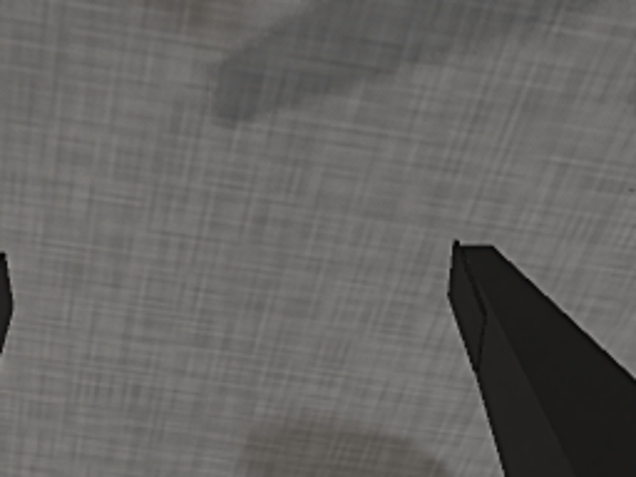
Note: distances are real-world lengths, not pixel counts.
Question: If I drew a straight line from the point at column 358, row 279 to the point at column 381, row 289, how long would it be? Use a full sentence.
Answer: Going straight from the point at column 358, row 279 to the point at column 381, row 289 covers 5 mm.

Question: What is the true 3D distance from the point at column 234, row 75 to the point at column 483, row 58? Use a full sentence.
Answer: As the crow flies, the point at column 234, row 75 to the point at column 483, row 58 is 38 mm.

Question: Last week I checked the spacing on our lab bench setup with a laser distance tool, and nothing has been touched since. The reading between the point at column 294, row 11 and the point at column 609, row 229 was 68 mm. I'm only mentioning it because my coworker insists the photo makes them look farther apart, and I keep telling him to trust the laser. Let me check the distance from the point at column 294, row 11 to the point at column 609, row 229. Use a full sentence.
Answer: In the real scene, the point at column 294, row 11 and the point at column 609, row 229 are separated by 68 mm, point to point.

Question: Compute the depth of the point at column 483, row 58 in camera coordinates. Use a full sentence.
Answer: In camera coordinates, the point at column 483, row 58 has a depth of 156 mm.

